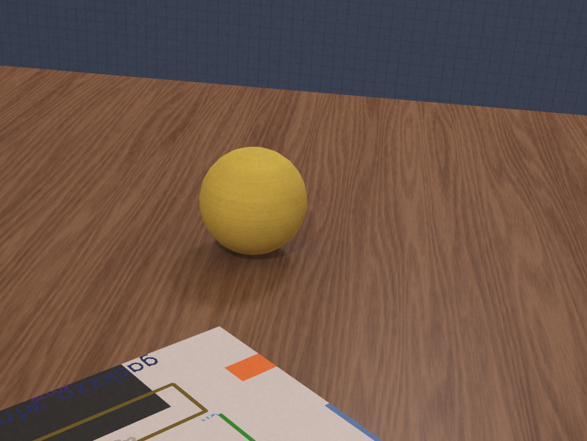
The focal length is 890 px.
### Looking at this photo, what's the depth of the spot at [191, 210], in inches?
15.6 inches

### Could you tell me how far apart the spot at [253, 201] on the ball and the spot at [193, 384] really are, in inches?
4.1 inches

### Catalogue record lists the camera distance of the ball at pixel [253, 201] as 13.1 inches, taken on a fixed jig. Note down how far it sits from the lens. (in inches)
13.1 inches

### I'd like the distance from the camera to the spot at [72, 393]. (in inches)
9.4 inches

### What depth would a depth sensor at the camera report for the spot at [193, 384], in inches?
9.6 inches

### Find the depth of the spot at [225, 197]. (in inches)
13.2 inches

